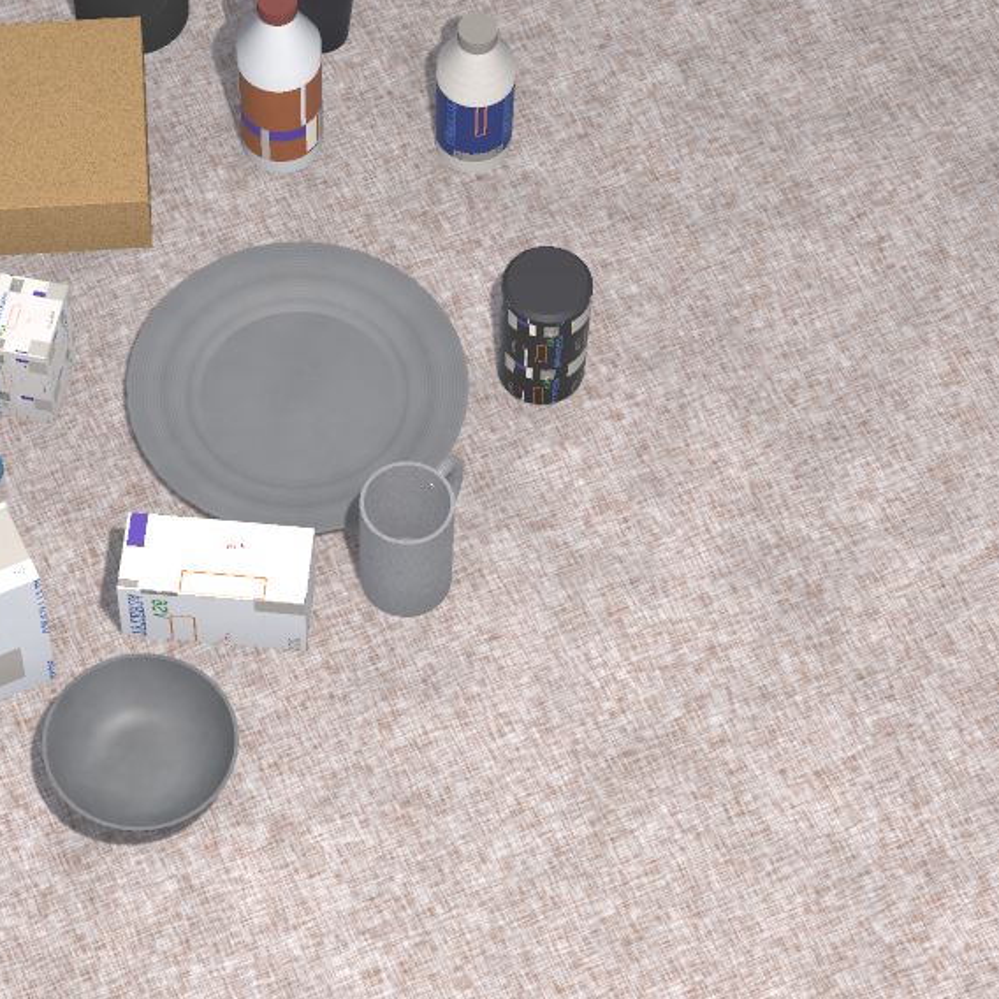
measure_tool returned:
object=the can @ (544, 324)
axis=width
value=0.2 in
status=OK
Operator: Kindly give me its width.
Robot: Roughly 0.2ft. The 0.2 in figure must have the wrong number or unit.
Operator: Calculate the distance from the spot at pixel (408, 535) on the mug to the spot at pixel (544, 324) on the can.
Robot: It's about 0.6ft.
